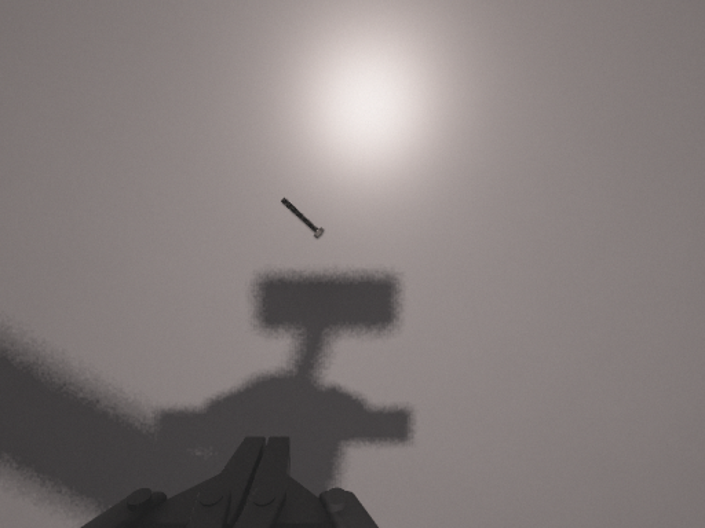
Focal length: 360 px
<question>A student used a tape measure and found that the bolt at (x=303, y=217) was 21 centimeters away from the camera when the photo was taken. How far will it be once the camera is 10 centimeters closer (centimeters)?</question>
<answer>11 centimeters</answer>
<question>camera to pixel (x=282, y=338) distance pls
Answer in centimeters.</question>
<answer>22.7 centimeters</answer>
